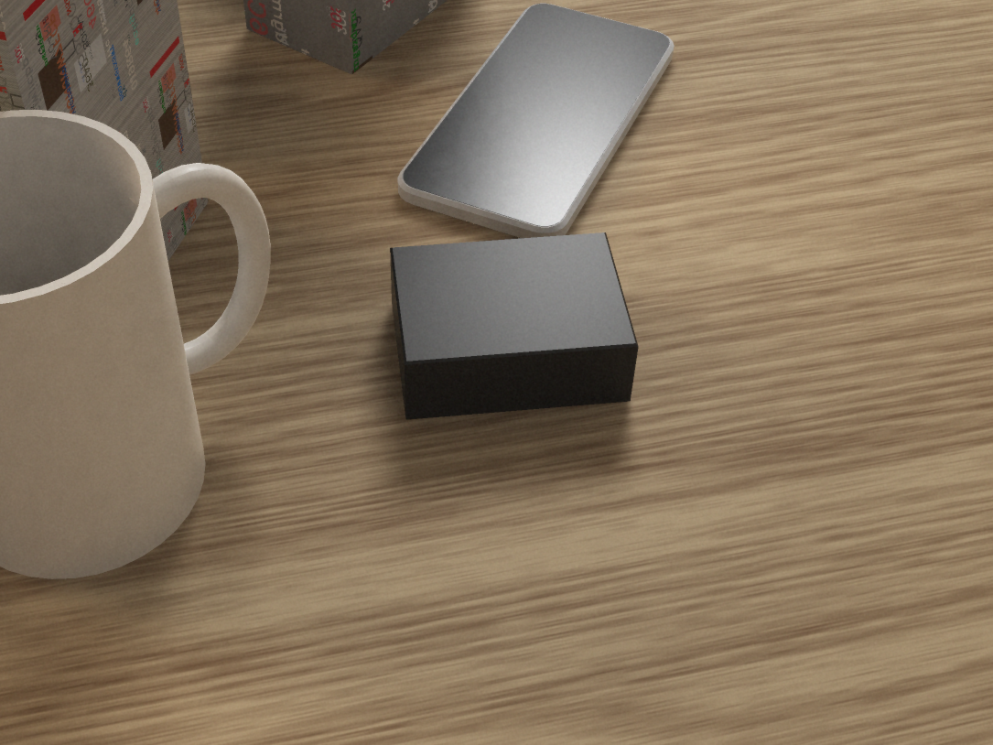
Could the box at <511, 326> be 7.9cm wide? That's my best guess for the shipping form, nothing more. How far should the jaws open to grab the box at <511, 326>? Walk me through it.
Distance from the camera ≈ 45.0 cm
Edges: (395, 334), (628, 314)
Span in pixels = √((628 - 395)² + (334 - 314)²) = 234 px
Focal length ≈ 1390 px
True span = distance from the camera × span in pixels / focal length = 45.0 × 234 / 1390 = 7.6 cm
